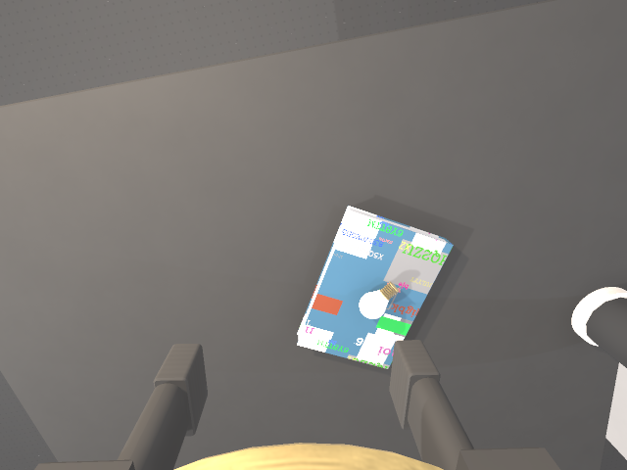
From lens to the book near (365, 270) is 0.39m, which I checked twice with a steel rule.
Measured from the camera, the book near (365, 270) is 0.39m away.
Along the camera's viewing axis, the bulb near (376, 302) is 0.37m out.
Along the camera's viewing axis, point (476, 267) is 0.42m out.
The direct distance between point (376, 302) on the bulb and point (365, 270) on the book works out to 0.04m.
